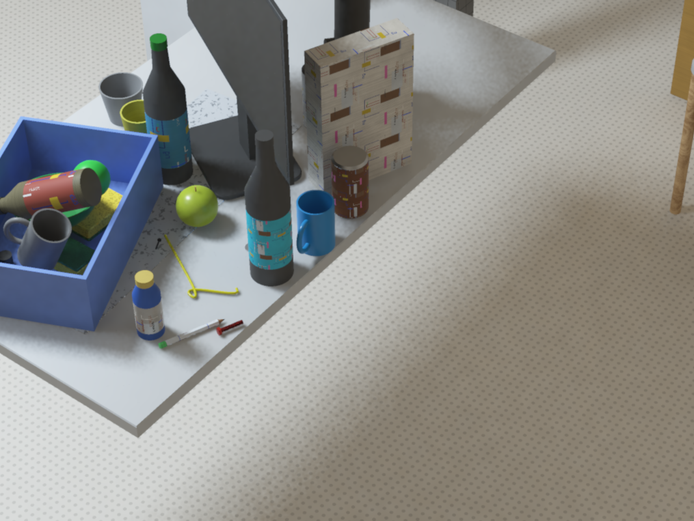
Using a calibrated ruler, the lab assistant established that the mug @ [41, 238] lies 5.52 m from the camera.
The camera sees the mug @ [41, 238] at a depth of 5.52 m.
